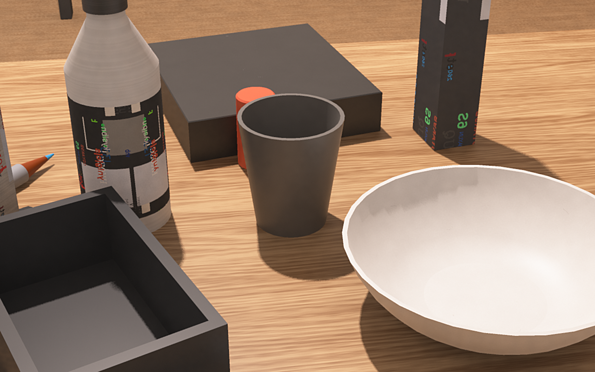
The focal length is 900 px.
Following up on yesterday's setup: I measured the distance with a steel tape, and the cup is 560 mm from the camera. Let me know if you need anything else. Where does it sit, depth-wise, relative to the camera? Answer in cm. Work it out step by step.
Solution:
Distance = 56.0 cm (your figure)
Answer: 56.0 cm
